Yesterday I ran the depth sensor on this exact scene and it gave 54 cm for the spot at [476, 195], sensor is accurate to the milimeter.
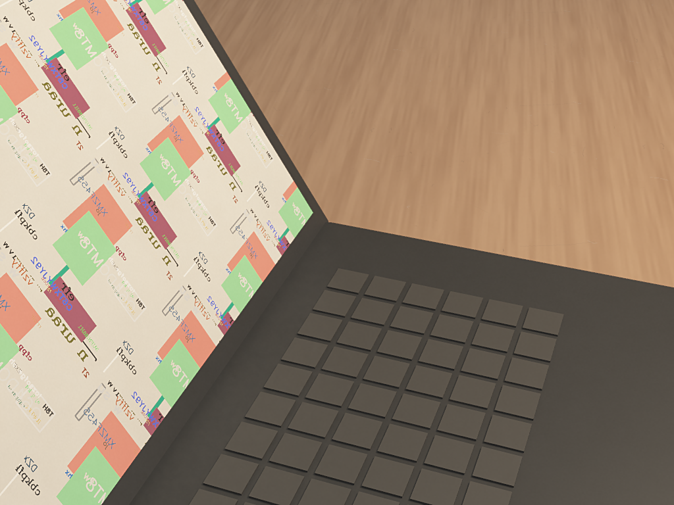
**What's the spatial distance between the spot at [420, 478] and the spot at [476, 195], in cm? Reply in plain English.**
The distance from the spot at [420, 478] to the spot at [476, 195] is 22.1 cm.

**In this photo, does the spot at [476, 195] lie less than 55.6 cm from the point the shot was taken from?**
Yes.

